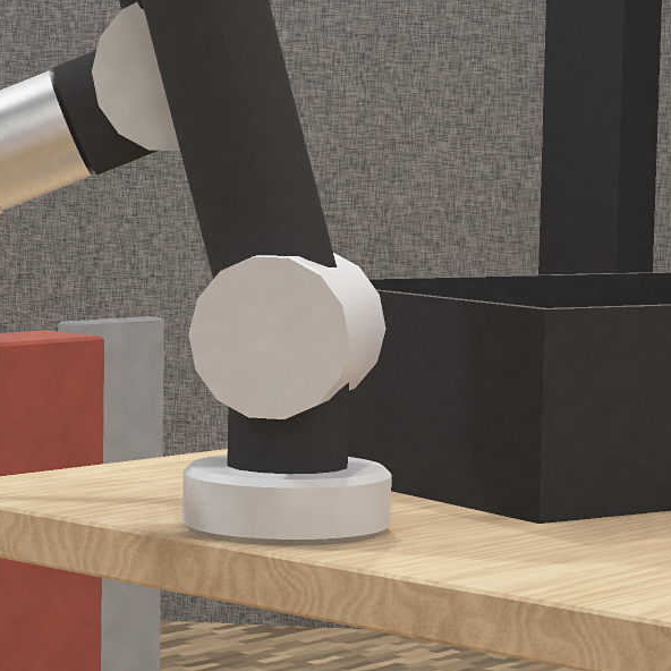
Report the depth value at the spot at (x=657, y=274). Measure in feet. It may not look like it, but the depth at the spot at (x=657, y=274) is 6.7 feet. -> 6.7 feet.
